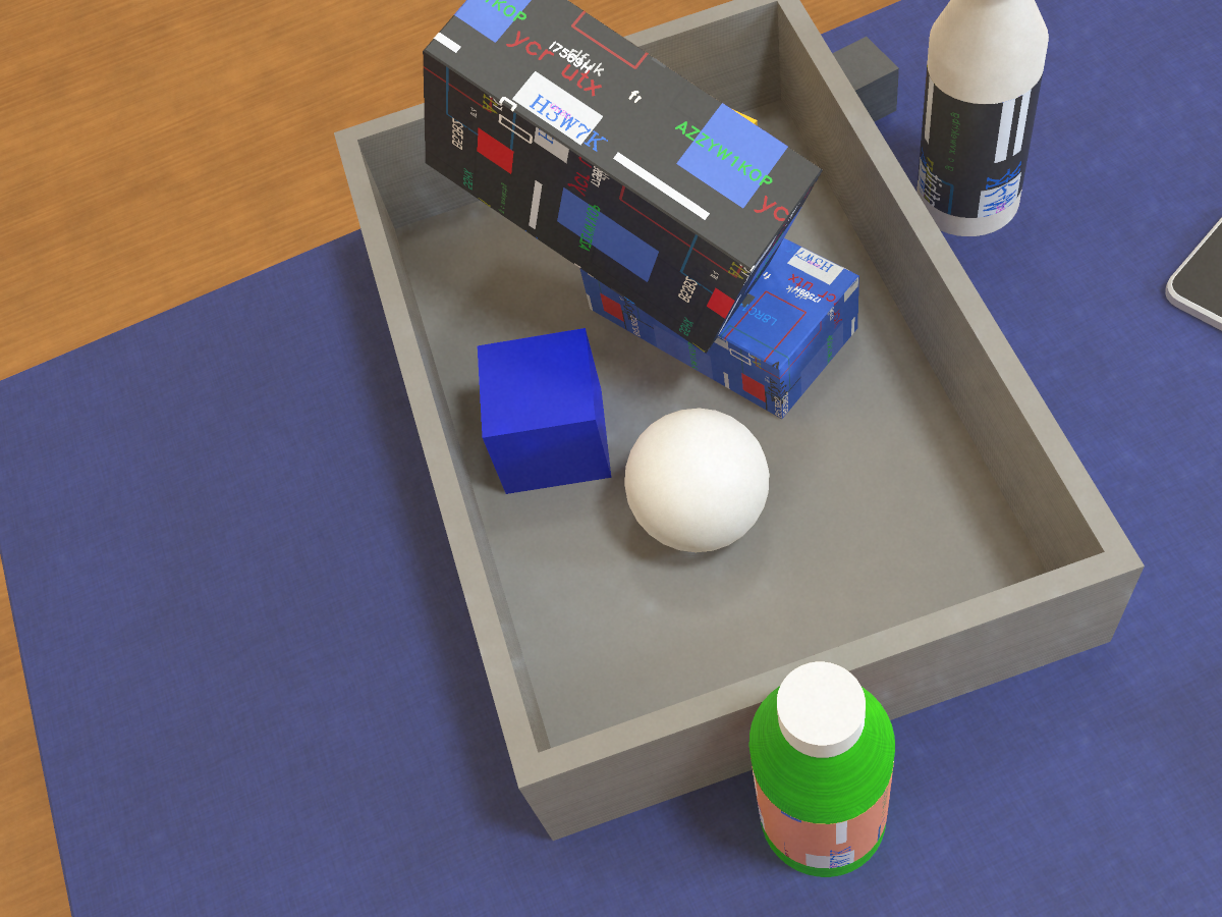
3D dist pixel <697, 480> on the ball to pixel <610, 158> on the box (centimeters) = 14.3
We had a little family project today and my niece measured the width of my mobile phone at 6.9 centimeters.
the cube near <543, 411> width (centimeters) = 5.8
